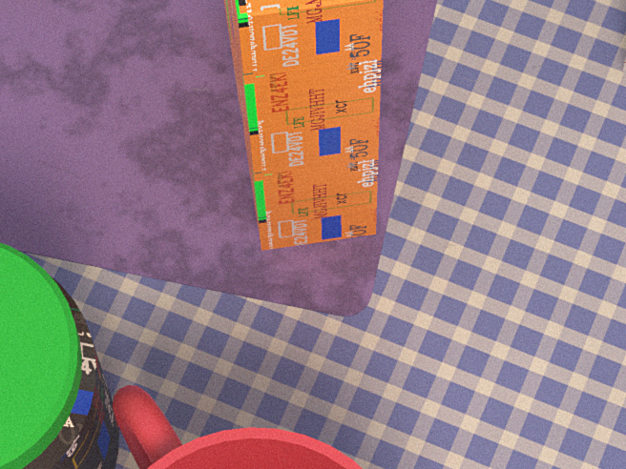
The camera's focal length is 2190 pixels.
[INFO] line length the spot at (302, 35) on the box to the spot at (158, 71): 17.4 centimetres.
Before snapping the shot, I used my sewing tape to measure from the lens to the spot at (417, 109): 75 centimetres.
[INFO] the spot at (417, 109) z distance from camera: 75 centimetres.
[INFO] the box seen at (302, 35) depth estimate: 58.9 centimetres.
